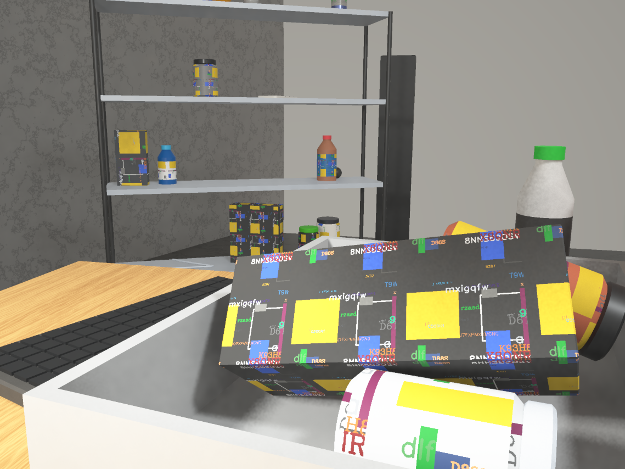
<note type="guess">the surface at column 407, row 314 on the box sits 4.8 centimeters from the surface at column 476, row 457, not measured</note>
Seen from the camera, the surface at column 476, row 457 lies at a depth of 26.7 centimeters.
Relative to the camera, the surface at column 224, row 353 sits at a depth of 36 centimeters.
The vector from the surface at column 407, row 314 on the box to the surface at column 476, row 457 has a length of 8.6 centimeters.
